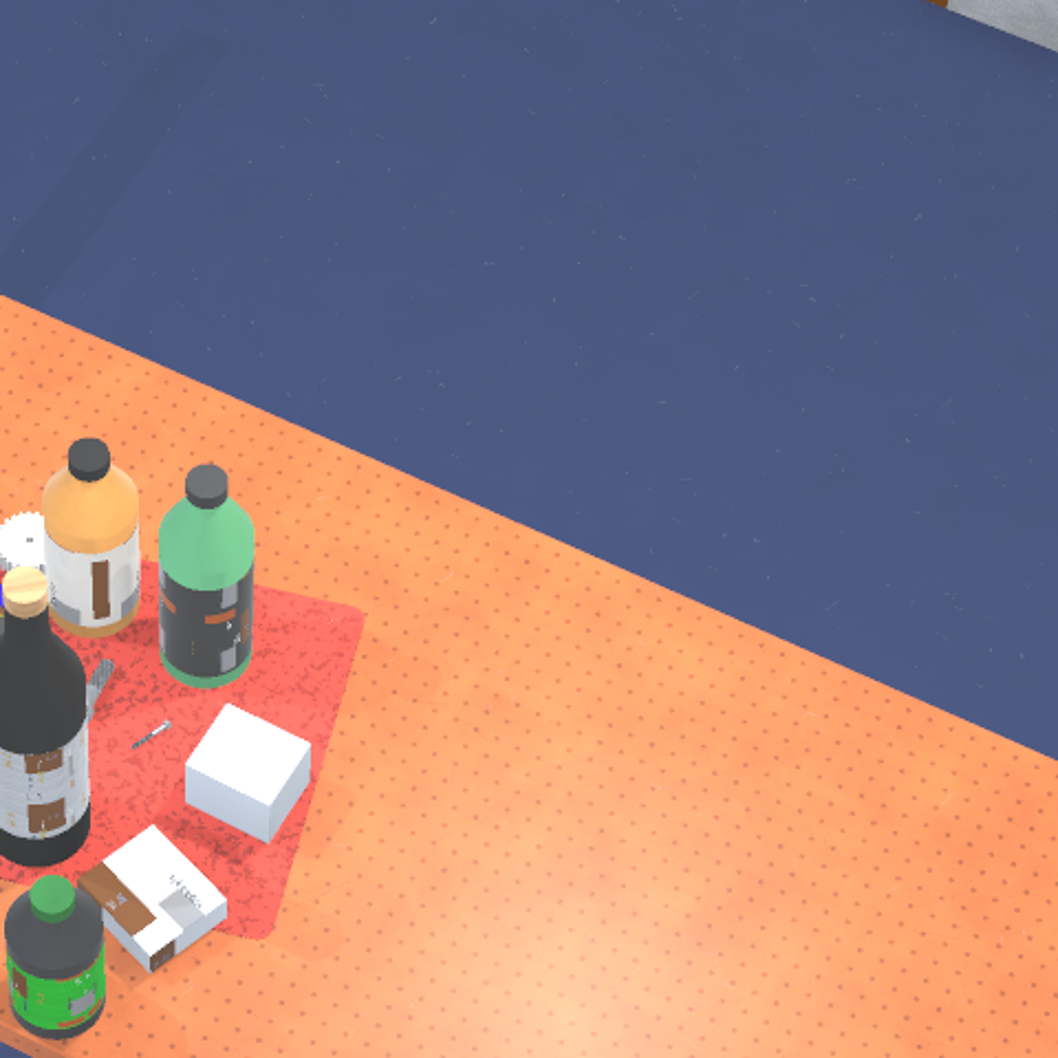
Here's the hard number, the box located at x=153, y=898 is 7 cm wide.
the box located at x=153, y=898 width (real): 7 cm
